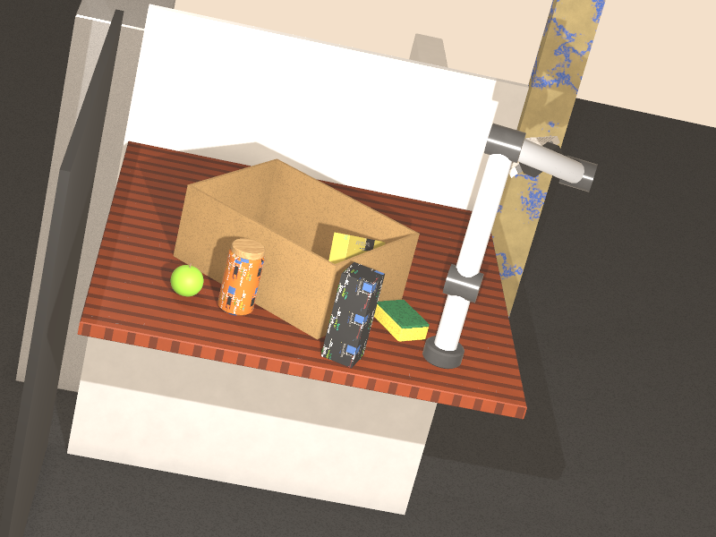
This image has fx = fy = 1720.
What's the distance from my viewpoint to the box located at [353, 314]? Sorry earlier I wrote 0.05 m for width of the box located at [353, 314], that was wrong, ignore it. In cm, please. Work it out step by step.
True size ≈ 8.2 cm
Endpoints: (333, 309), (372, 320)
Apparent size = √((372 − 333)² + (320 − 309)²) = 41 px
Distance from the camera = focal length × true size / apparent size = 1720 × 8.2 / 41 = 344.0 cm
